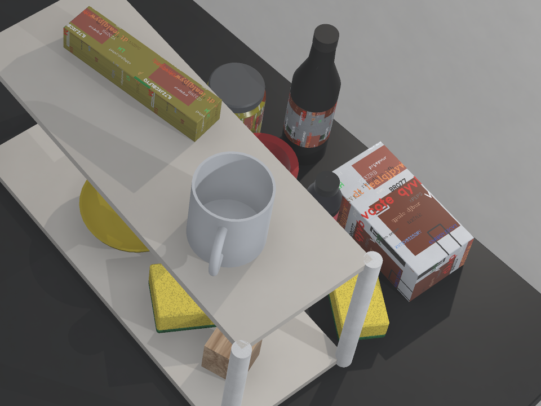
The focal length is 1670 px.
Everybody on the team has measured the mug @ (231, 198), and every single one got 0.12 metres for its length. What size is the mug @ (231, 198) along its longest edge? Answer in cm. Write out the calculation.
Physical size ~ 12.0 cm (given)
No estimate is needed, so the answer is 12.0 cm.
